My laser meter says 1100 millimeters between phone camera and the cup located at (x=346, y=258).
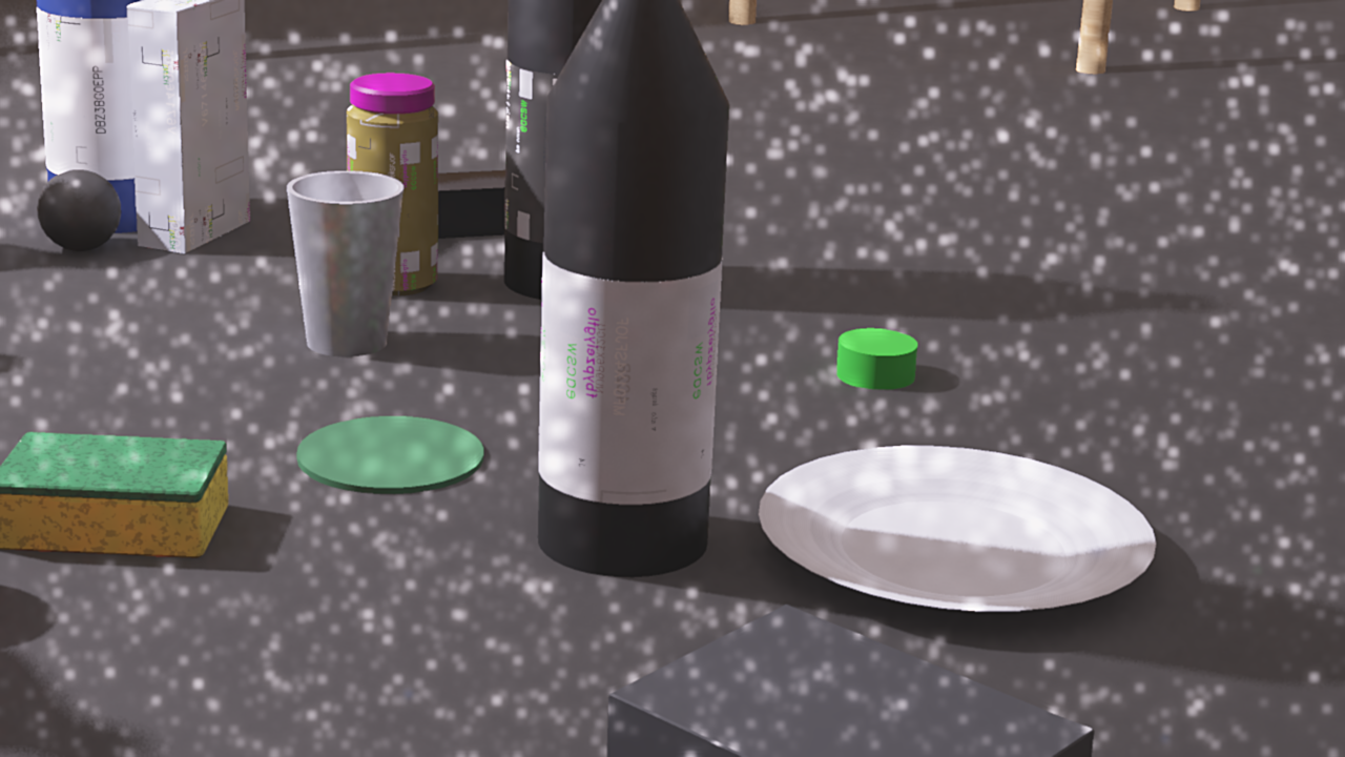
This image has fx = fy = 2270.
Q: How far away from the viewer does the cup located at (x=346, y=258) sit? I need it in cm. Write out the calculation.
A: Depth = 110.0 cm, as given
Answer: 110.0 cm
